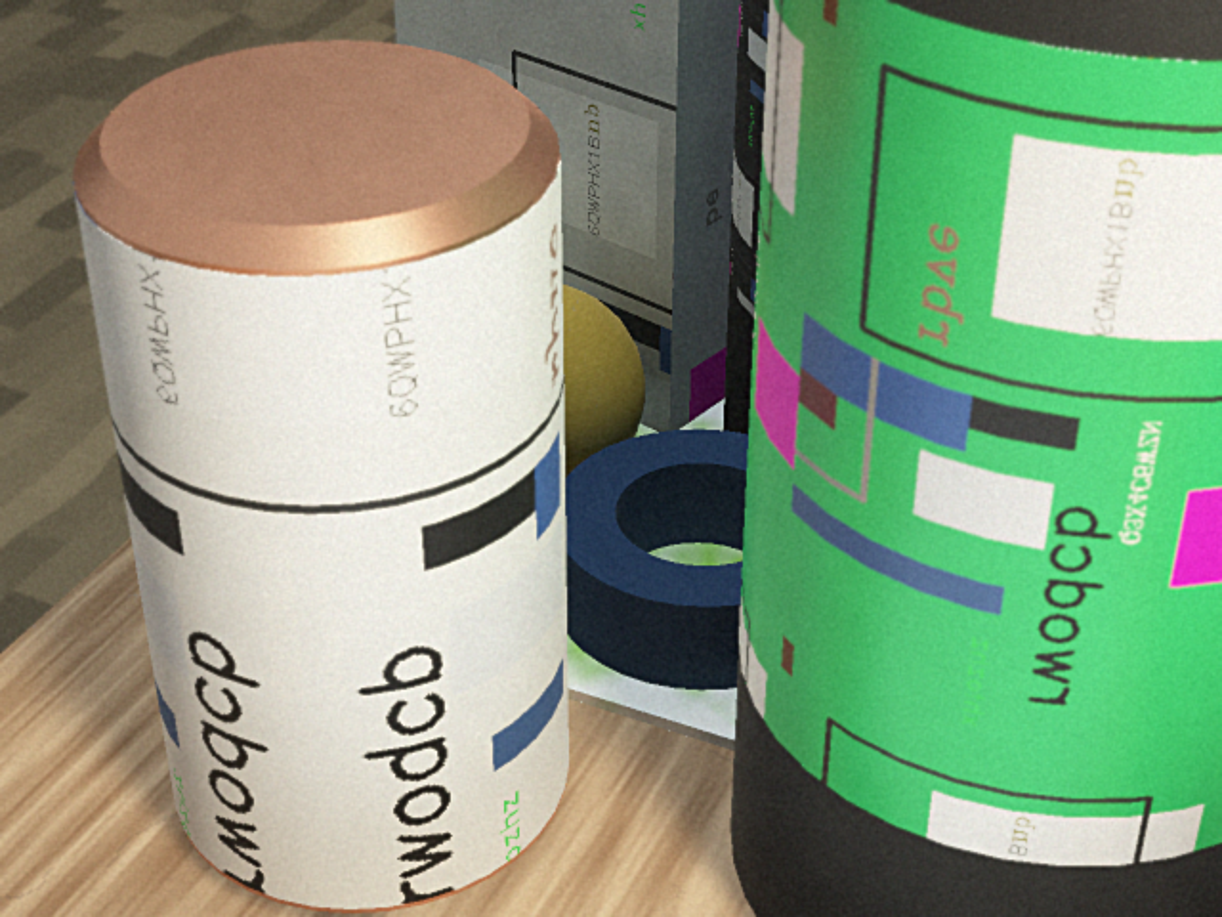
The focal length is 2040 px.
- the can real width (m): 0.064
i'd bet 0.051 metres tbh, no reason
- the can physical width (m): 0.064
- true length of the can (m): 0.132
